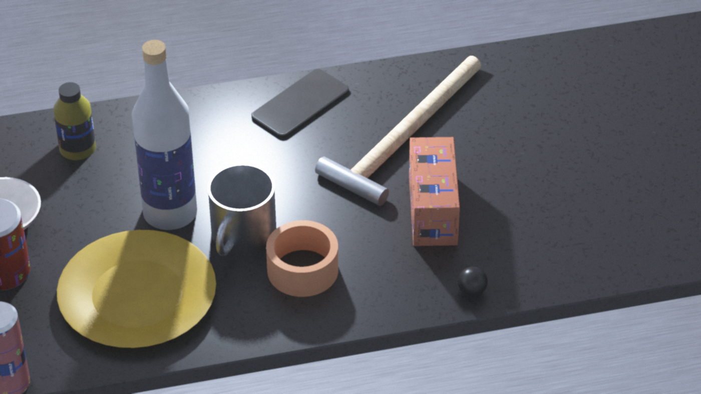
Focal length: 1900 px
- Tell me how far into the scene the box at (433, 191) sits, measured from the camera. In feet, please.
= 8.5
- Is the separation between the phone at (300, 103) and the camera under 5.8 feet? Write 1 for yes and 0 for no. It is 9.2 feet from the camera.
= 0
